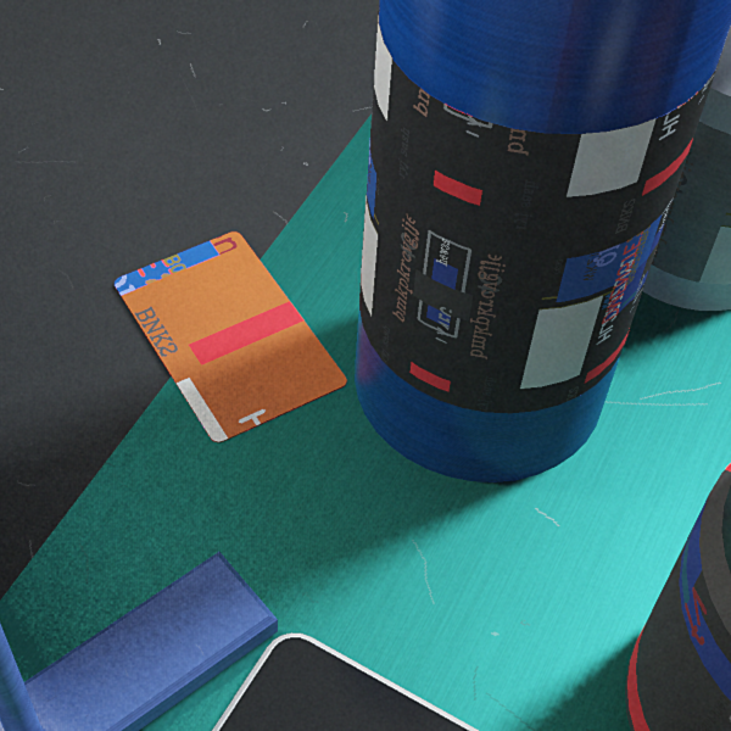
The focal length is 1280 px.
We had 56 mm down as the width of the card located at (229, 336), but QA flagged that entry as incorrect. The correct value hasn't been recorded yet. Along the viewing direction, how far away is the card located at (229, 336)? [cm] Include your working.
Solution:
True size ≈ 5.4 cm
Endpoints: (169, 371), (286, 297)
Size in pixels = √((286 − 169)² + (371 − 297)²) = 138 px
Depth = focal length × true size ÷ size in pixels = 1280 × 5.4 ÷ 138 = 50.1 cm
